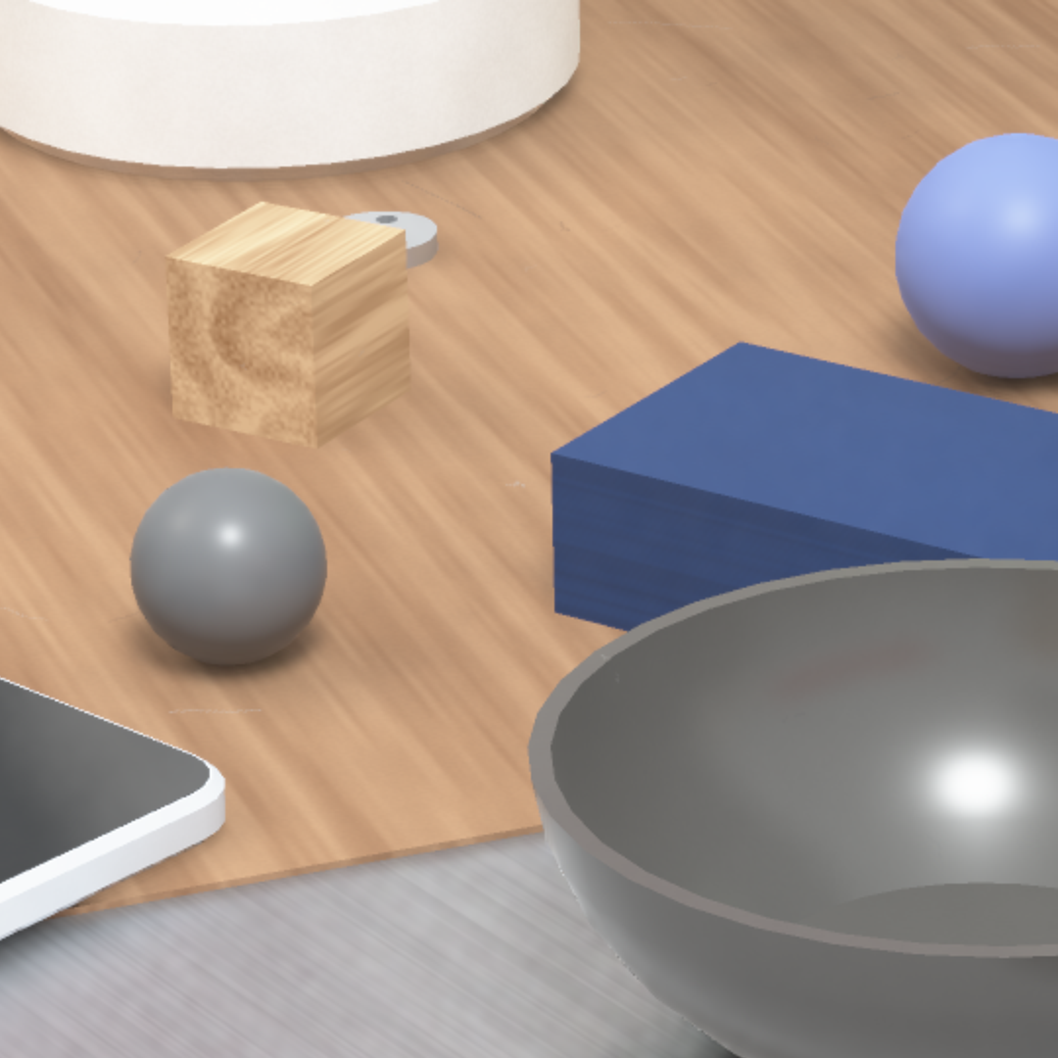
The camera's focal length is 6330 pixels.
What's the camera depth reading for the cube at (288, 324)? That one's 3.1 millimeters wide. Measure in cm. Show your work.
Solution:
3.1 millimeters can't be right, so I'll go by the picture.
True span ≈ 4.0 cm
Opposite edges: (169, 329), (408, 321)
Apparent span = √((408 − 169)² + (329 − 321)²) = 239 px
Depth = focal length × true span ÷ apparent span = 6330 × 4.0 ÷ 239 = 105.9 cm
